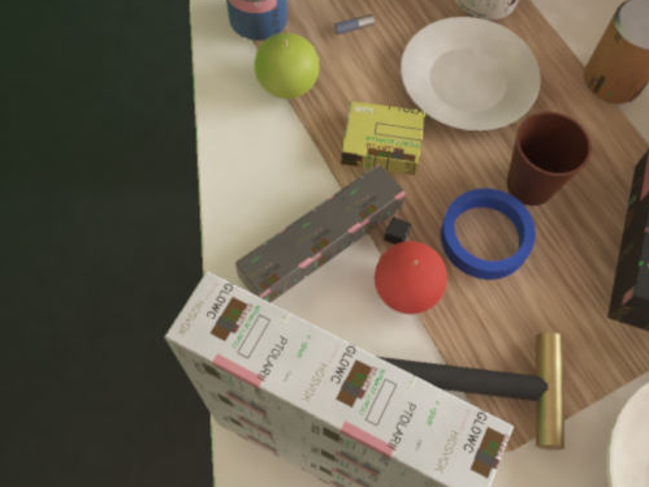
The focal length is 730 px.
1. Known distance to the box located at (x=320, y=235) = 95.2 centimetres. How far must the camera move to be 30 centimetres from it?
65.2 centimetres
